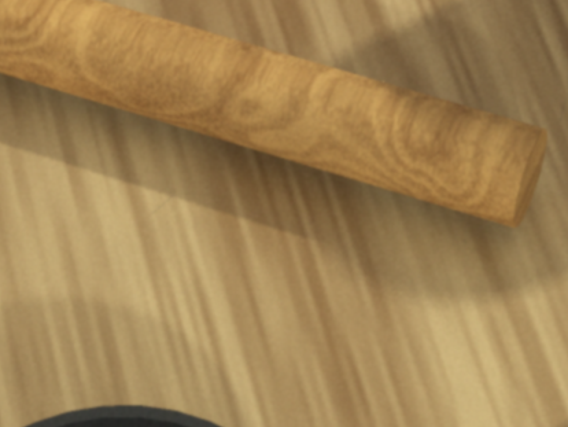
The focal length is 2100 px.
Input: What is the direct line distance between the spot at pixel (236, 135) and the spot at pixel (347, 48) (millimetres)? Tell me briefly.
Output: 48 millimeters or so.
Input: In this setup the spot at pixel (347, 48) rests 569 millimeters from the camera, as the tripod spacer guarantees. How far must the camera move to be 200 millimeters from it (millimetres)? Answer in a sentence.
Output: That comes to 369 millimeters.
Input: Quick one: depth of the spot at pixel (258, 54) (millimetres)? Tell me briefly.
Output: 536 millimeters from the camera.
